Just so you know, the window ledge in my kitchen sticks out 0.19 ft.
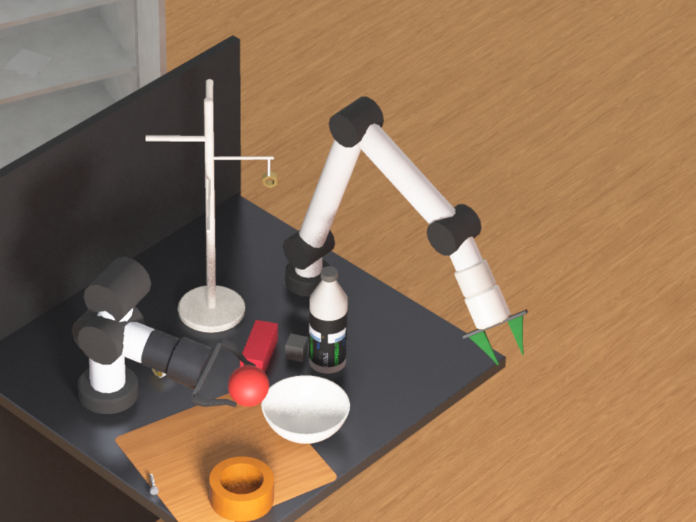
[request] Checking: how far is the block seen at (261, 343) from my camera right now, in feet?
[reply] 16.4 ft
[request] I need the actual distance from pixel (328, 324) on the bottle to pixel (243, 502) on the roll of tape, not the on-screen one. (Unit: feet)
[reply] 1.4 ft
